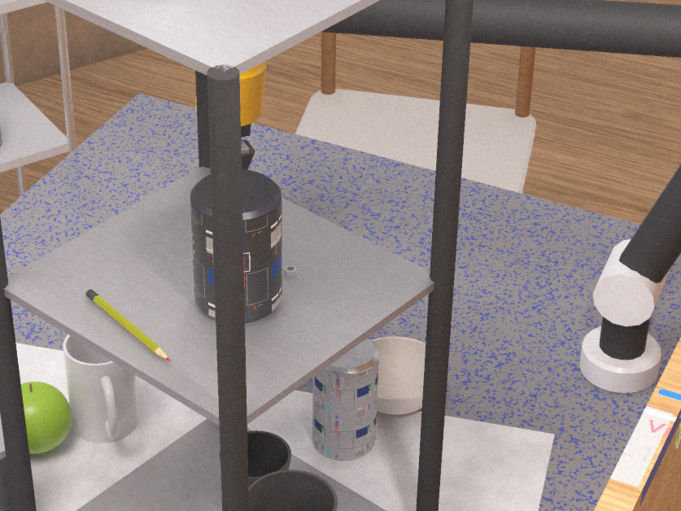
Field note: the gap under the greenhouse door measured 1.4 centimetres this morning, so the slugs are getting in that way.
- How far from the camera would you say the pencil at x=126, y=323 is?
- 140 centimetres
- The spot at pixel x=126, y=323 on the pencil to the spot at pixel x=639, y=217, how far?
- 254.7 centimetres
